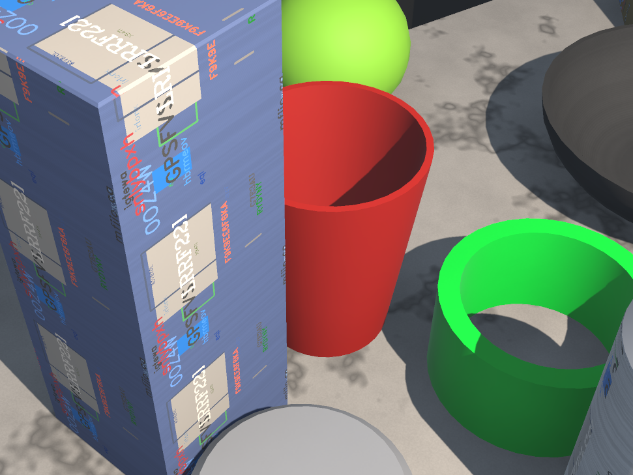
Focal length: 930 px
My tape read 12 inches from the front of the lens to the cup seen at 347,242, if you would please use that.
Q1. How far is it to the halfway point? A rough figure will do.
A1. That comes to 6 inches.

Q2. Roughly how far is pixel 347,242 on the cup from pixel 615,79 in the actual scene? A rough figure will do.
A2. It comes to 9 inches.

